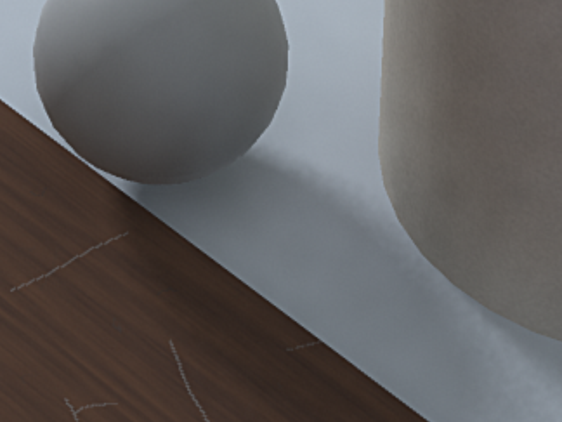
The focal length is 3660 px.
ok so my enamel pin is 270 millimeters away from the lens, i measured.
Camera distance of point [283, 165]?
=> Around 585 millimeters.
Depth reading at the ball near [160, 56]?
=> Around 551 millimeters.
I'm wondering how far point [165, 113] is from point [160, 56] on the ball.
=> Around 9 millimeters.
